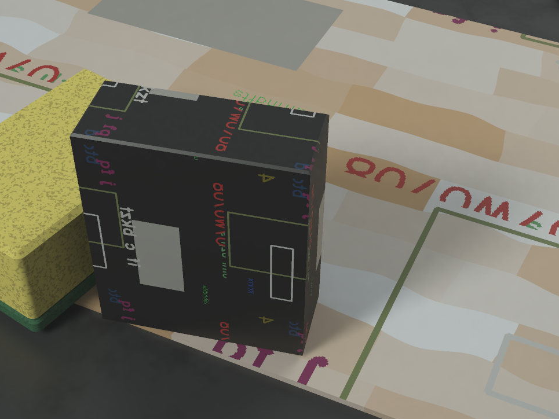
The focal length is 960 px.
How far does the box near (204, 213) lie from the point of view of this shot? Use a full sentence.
Along the camera's viewing axis, the box near (204, 213) is 298 mm out.
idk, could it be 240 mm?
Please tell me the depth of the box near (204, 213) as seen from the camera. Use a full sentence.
The camera sees the box near (204, 213) at a depth of 298 mm.
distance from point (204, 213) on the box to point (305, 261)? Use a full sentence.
The 3D distance between point (204, 213) on the box and point (305, 261) comes to 35 mm.
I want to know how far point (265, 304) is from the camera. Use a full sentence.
The range from the camera to point (265, 304) is 321 mm.
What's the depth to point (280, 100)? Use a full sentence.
The camera sees point (280, 100) at a depth of 444 mm.
